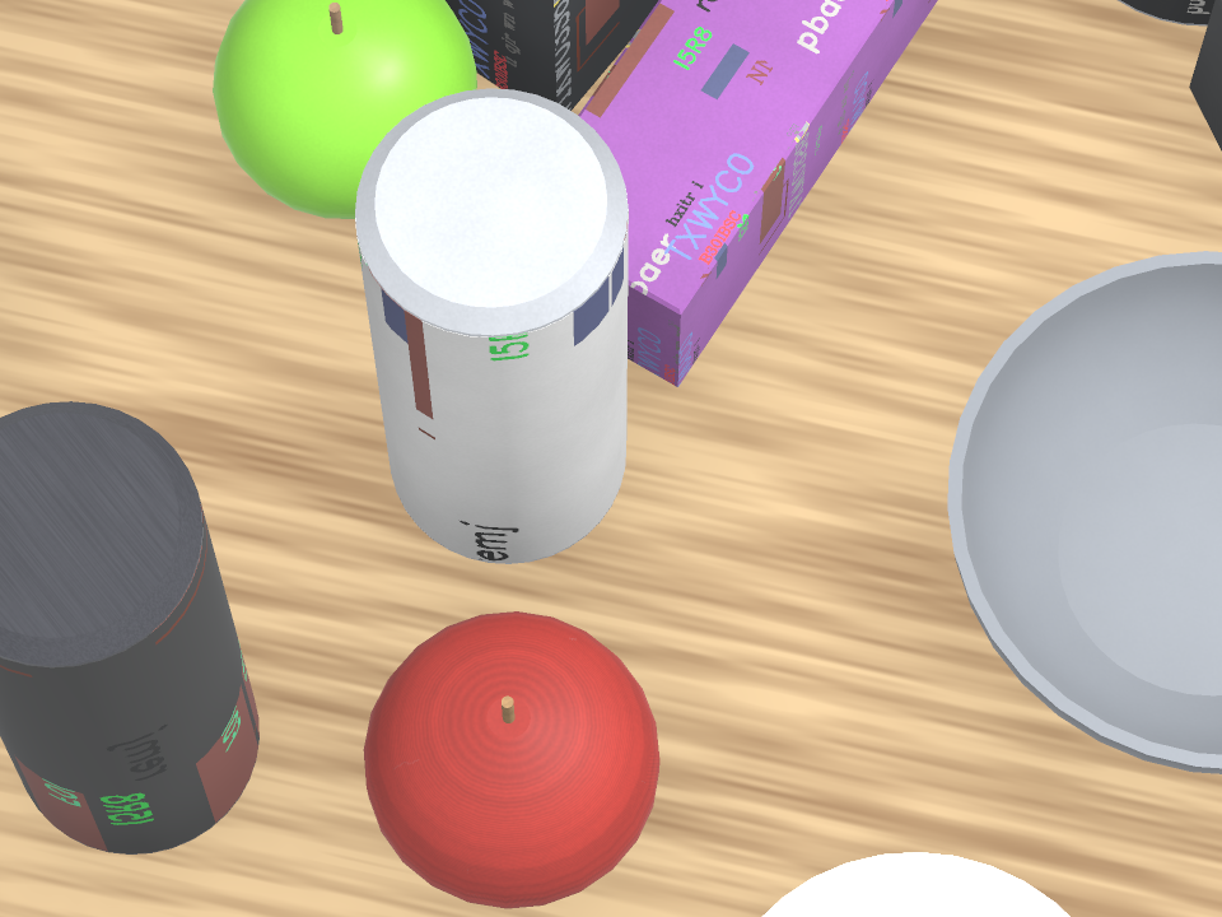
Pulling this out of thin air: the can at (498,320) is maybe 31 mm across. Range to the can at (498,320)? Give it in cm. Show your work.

Actual size ≈ 5.2 cm
Edges: (369, 326), (626, 326)
Size in pixels = 626 - 369 = 257 px
Focal length ≈ 3860 px
Depth = focal length · actual size / size in pixels = 3860 · 5.2 / 257 = 78.1 cm
